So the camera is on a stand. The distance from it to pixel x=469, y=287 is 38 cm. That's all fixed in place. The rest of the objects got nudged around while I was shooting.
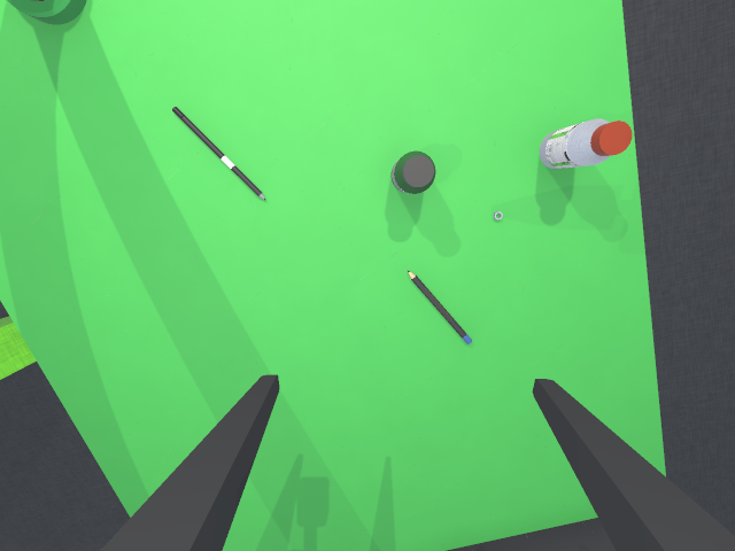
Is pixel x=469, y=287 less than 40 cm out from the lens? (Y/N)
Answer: Y.
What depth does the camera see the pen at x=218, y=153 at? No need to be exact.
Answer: 34 cm.
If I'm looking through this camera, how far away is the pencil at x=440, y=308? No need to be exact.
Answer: 38 cm.
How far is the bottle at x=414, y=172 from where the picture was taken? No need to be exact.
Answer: 28 cm.
